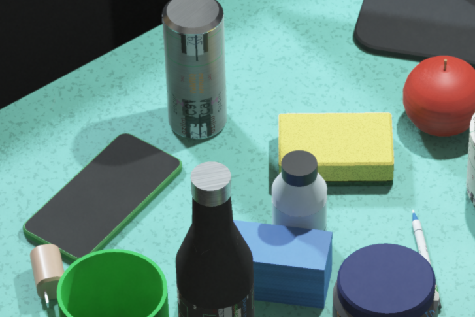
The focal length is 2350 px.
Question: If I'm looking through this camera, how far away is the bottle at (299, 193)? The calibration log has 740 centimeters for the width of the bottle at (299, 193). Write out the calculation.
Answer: 740 centimeters can't be right, so I'll go by the picture.
Real size ≈ 4.5 cm
Opposite edges: (272, 190), (326, 190)
Size in the image = 326 - 272 = 54 px
Distance from the camera = focal length · real size / size in the image = 2350 · 4.5 / 54 = 195.8 cm
